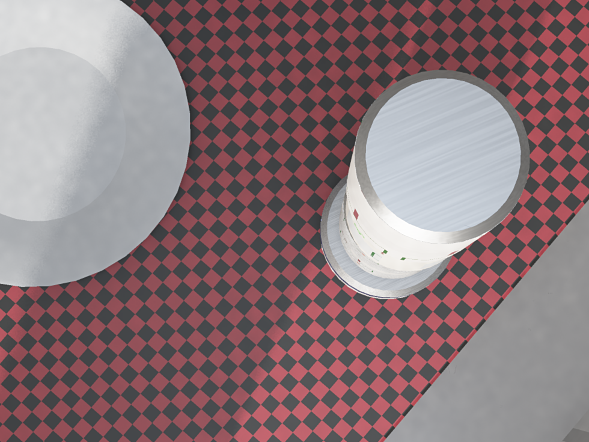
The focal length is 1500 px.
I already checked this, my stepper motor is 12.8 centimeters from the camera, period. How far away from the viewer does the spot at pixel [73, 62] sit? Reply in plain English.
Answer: The depth is 96.9 centimeters.
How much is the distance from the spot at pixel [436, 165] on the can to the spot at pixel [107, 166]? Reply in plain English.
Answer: 43.7 centimeters
